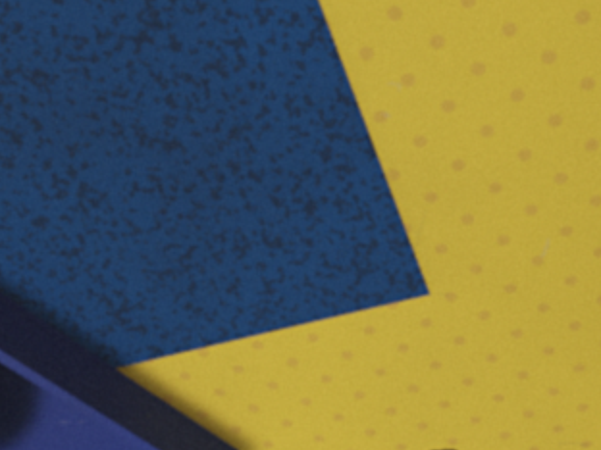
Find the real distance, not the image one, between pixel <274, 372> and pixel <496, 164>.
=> Roughly 97 millimeters in a straight line.
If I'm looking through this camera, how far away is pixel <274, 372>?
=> Somewhere near 300 millimeters.
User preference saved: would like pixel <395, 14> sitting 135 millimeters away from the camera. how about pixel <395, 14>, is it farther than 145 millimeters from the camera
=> yep
